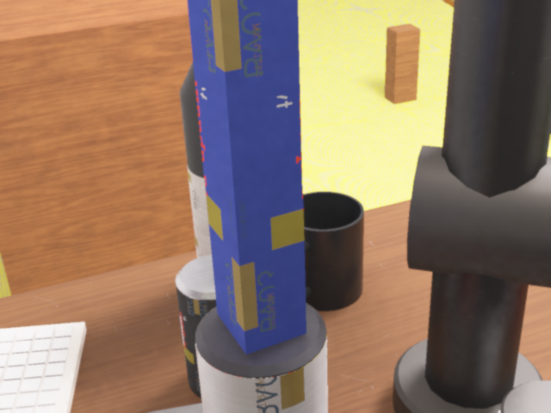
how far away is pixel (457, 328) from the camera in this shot 23.3 in.
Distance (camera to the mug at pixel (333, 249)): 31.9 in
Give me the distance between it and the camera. 31.9 in.
